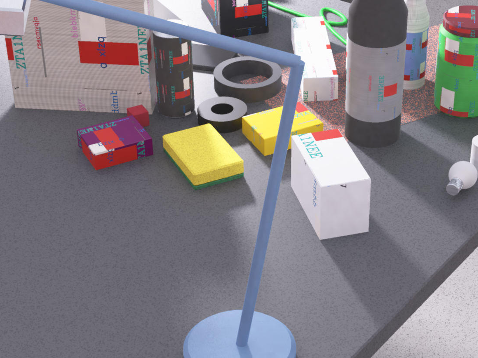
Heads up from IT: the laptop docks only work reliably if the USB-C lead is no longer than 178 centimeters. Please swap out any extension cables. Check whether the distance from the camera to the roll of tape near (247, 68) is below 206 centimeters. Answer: yes
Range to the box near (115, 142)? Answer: approximately 152 centimeters
